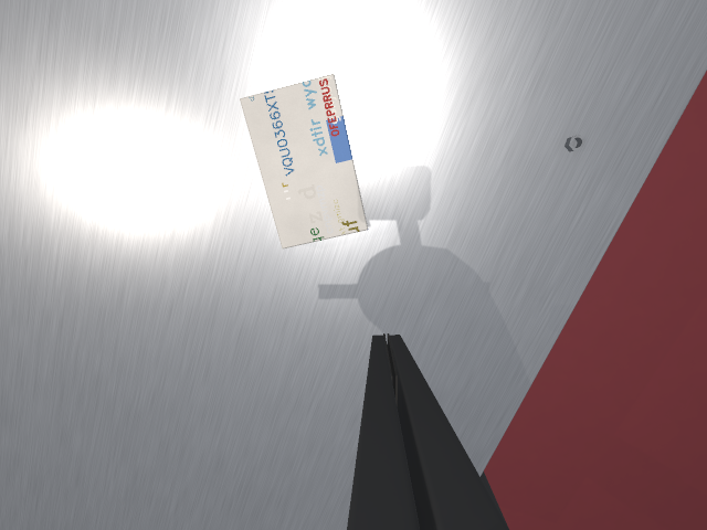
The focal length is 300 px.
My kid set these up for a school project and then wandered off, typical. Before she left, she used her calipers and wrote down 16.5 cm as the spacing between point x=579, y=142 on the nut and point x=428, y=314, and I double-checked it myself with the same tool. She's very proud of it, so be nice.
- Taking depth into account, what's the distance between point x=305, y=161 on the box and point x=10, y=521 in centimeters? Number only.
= 47.8
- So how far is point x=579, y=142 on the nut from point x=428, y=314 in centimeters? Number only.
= 16.5
